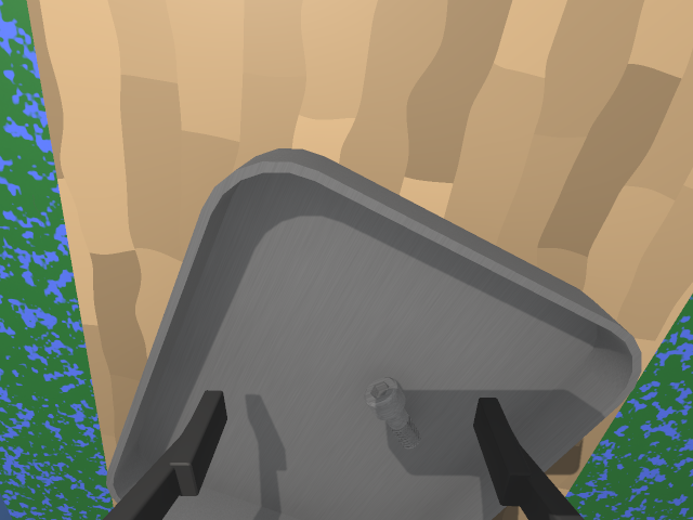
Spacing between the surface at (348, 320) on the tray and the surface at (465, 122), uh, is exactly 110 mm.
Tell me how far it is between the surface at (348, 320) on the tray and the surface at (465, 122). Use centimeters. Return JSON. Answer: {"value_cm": 11}
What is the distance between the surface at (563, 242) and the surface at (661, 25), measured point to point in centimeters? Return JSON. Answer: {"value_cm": 9.1}
